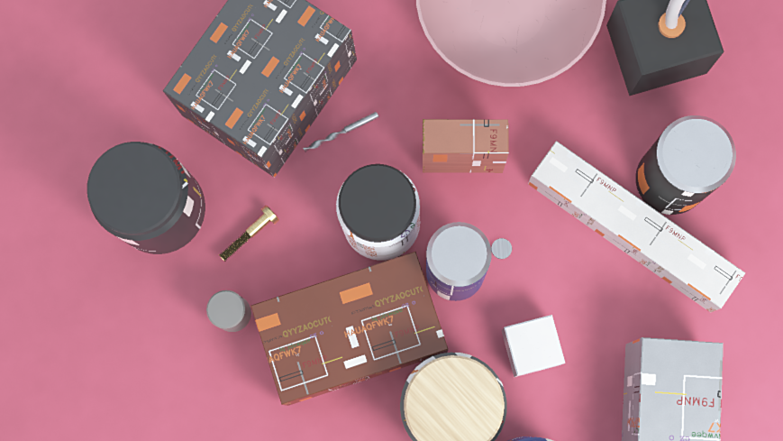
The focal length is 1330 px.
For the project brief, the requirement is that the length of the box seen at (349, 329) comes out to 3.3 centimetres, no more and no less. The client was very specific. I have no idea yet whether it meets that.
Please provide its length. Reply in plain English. The overall length of the box seen at (349, 329) works out to 14.9 centimetres.
